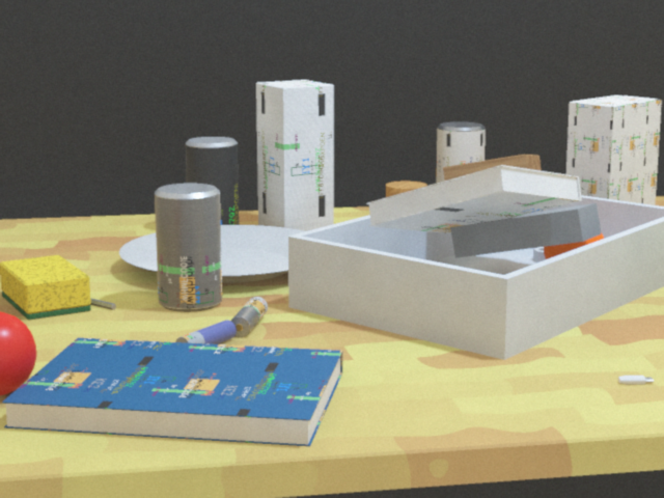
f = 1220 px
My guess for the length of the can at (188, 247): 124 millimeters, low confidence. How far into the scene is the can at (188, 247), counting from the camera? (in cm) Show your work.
Real size ≈ 12.9 cm
Opposite edges: (187, 183), (190, 311)
Apparent size = √((190 - 187)² + (311 - 183)²) = 128 px
Distance = focal length · real size / apparent size = 1220 · 12.9 / 128 = 123.0 cm
